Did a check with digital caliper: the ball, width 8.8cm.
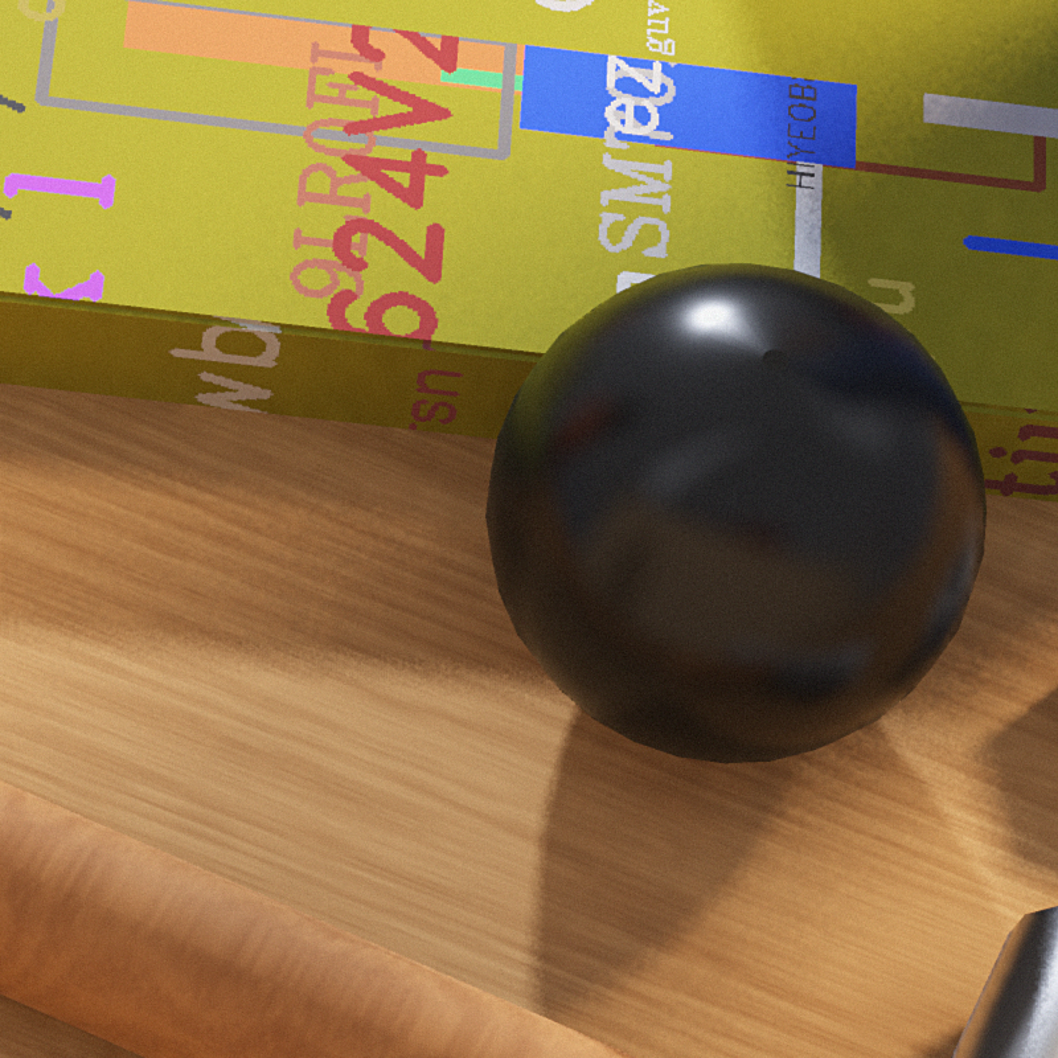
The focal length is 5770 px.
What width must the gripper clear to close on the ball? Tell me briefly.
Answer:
That's given as 8.8cm.
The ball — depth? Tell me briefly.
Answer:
98.8cm from the camera.
